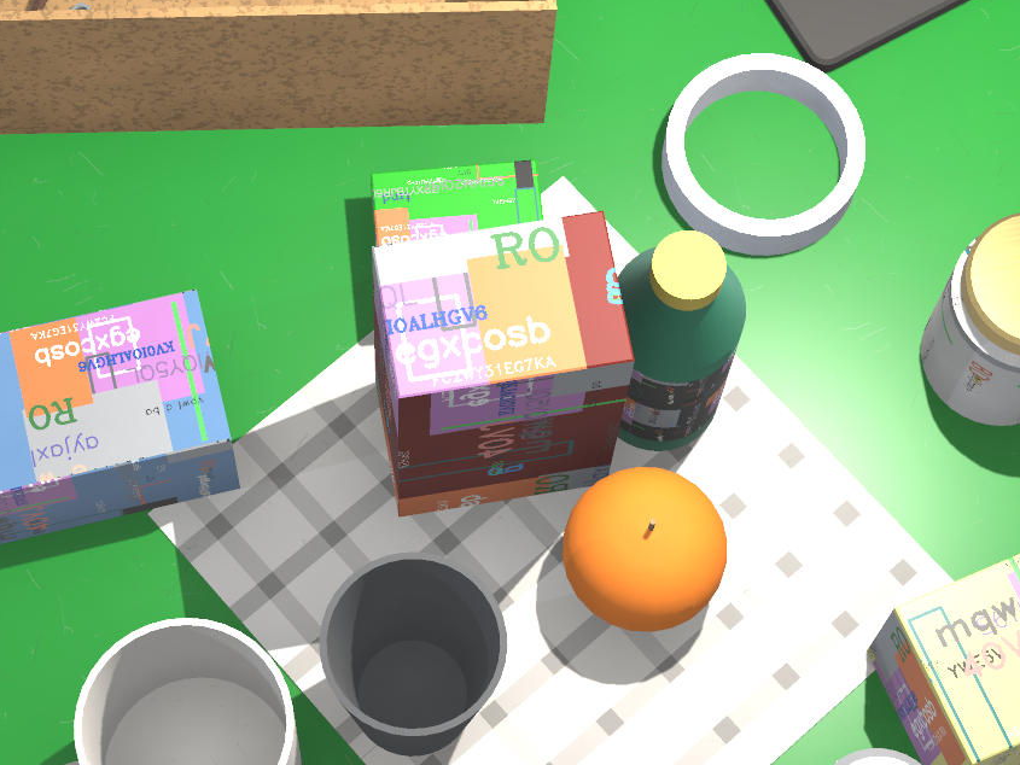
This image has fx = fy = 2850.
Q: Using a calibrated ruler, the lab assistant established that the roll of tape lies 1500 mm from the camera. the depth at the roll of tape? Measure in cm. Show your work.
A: Distance: about 150.0 cm (given)
So the depth is 150.0 cm.
